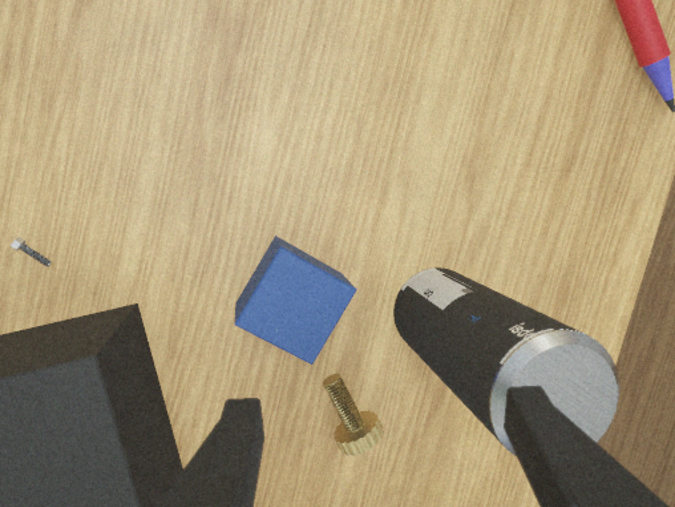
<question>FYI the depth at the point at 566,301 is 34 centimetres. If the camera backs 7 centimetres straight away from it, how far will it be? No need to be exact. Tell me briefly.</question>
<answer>That would be 41 centimetres.</answer>
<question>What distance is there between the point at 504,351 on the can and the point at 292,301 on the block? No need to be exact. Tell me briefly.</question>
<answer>It comes to 11 centimetres.</answer>
